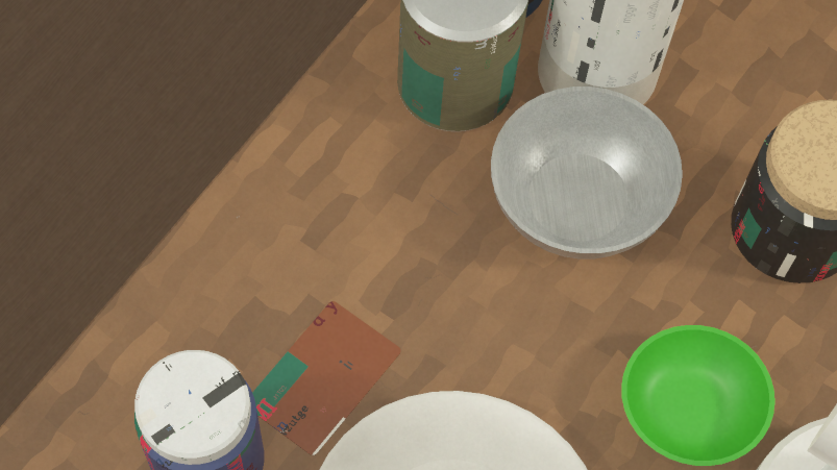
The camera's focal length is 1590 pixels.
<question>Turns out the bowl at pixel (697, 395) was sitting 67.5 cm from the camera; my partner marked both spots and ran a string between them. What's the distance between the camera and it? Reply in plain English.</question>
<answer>Along the camera's viewing axis, the bowl at pixel (697, 395) is 67.5 cm out.</answer>
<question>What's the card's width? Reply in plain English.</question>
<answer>The physical width of the card comes out to 3.9 cm.</answer>
